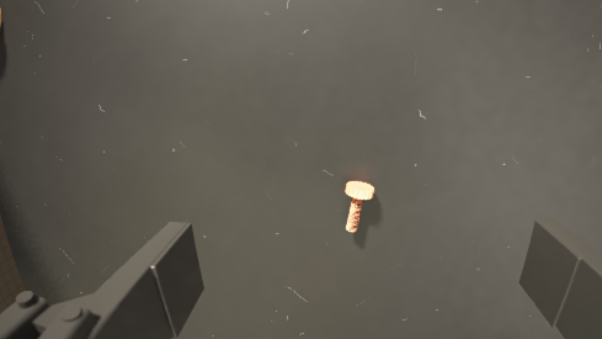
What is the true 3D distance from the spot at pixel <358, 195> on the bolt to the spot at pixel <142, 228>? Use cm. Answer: 14
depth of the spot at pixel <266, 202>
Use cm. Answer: 18.6
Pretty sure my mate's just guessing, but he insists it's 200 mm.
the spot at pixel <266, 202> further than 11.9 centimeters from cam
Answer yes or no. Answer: yes
